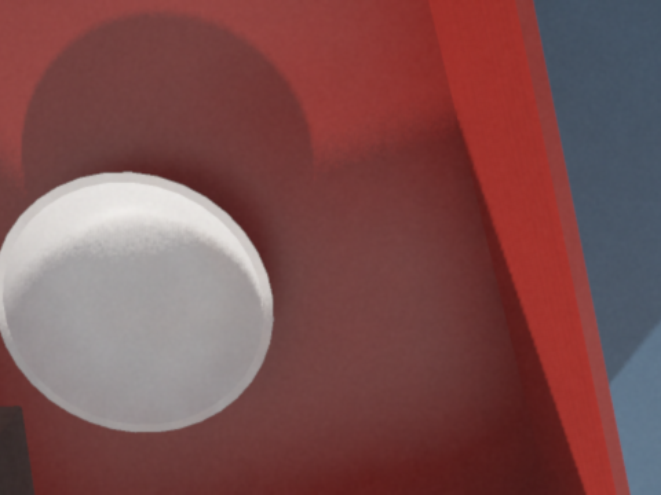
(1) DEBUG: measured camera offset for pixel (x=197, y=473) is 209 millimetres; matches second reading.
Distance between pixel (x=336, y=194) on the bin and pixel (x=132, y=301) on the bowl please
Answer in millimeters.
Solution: About 70 millimetres.
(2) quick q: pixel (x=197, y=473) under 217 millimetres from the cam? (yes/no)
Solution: Yes.
